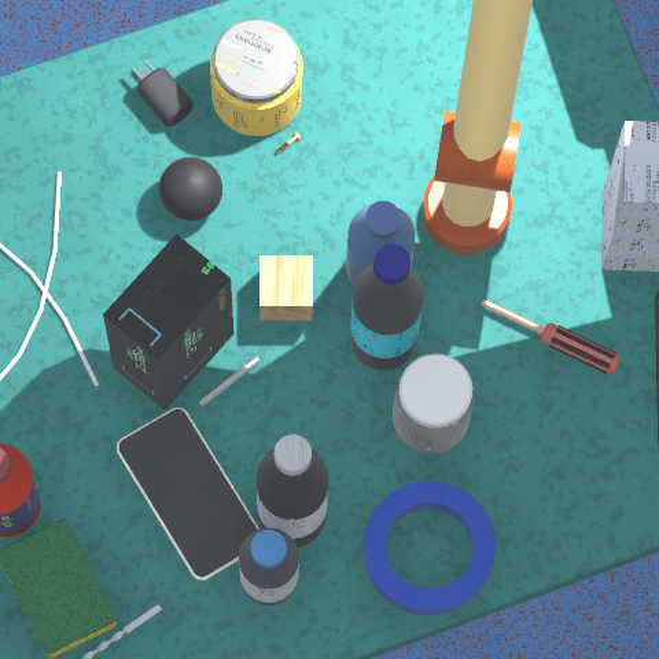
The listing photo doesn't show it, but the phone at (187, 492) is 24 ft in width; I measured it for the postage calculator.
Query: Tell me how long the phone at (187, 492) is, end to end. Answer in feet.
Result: 0.5 ft.
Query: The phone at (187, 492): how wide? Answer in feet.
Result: That 24 ft doesn't fit this picture. I'd estimate 0.2 ft.
